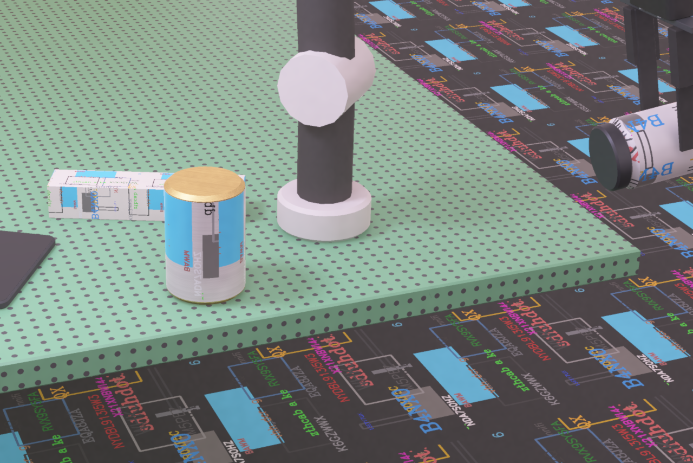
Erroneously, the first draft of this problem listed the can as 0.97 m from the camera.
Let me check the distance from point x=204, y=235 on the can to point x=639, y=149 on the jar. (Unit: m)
The 3D distance between point x=204, y=235 on the can and point x=639, y=149 on the jar comes to 0.4 m.

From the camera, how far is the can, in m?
The can has a depth from the camera of 1.35 m.

